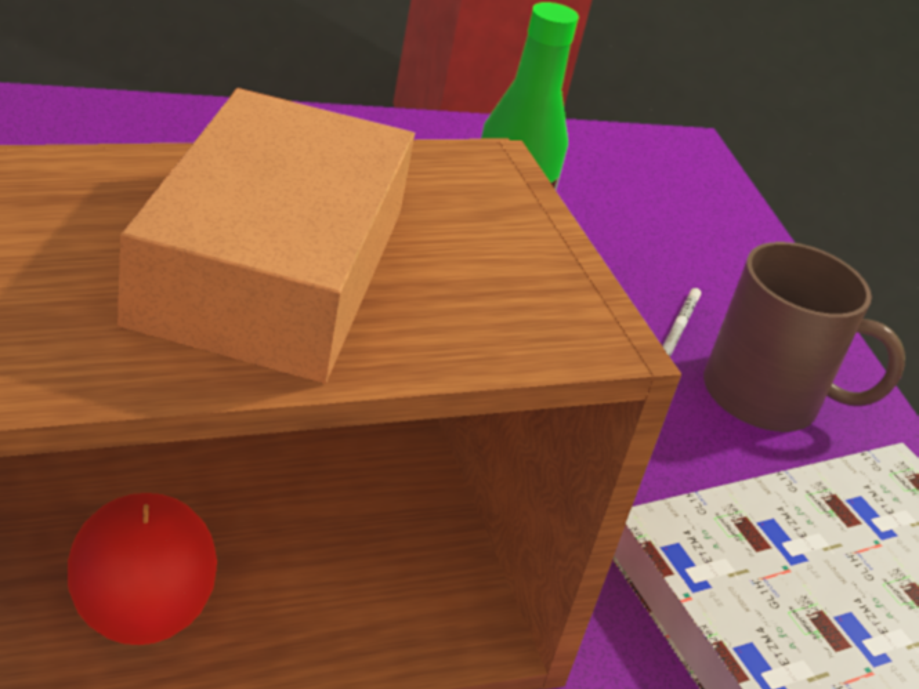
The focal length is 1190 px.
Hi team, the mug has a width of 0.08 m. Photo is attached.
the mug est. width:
0.08 m
